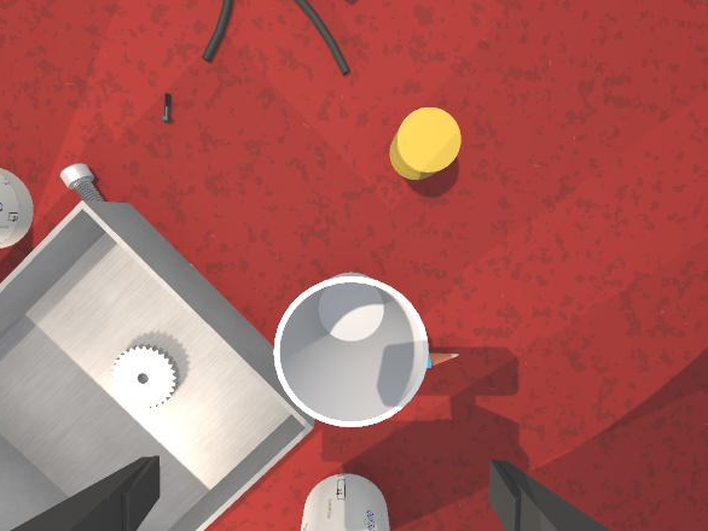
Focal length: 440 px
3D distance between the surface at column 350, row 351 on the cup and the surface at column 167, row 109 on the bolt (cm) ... 22
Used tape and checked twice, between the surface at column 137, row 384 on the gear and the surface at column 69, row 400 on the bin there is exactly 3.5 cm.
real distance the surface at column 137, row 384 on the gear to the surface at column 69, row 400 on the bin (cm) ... 3.5
